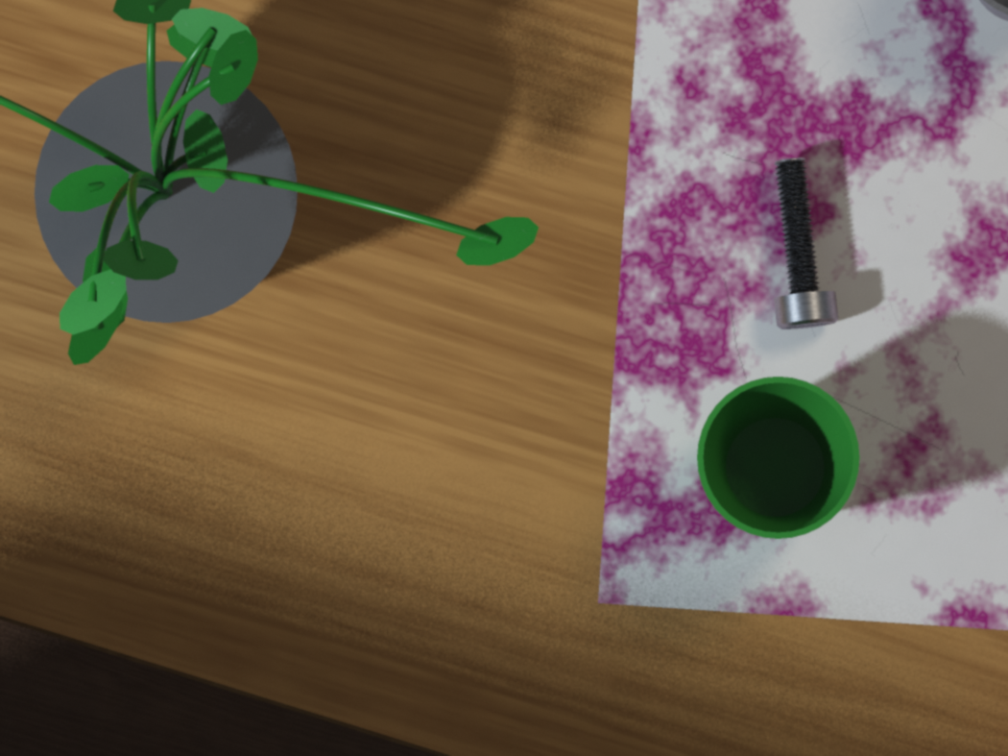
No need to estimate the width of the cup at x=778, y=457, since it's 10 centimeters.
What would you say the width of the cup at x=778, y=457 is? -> 10 centimeters
